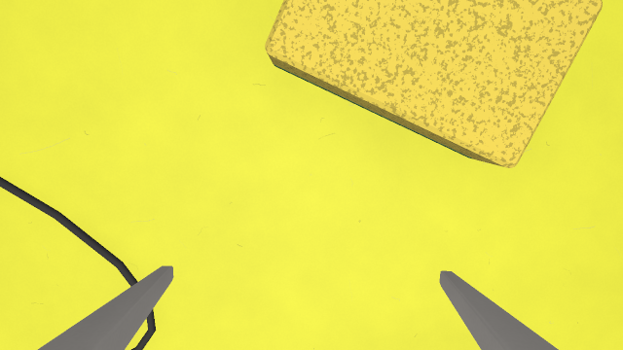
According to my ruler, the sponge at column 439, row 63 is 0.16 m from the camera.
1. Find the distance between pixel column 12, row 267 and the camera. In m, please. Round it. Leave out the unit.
0.21
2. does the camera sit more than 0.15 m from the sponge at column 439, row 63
yes
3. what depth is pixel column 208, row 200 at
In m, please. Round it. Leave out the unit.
0.21
